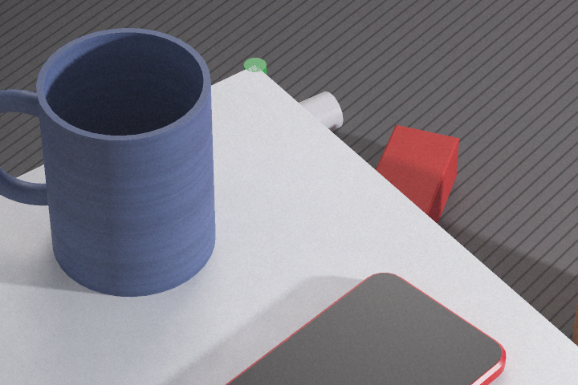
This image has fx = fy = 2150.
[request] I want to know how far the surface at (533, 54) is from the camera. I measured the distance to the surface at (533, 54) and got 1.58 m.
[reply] 1.58 m
